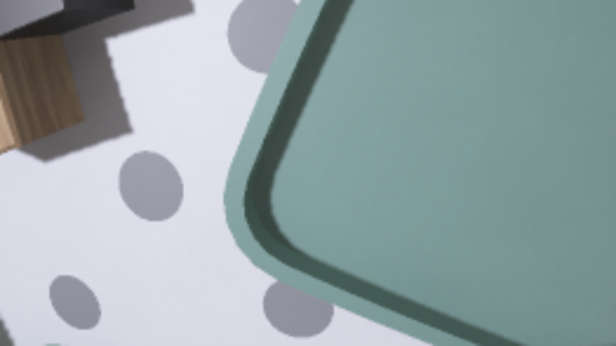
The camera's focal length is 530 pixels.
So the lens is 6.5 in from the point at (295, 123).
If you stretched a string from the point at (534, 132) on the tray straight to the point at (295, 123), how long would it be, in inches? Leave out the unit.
2.9
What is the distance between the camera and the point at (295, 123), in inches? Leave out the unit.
6.5
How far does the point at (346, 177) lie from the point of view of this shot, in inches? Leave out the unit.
6.6
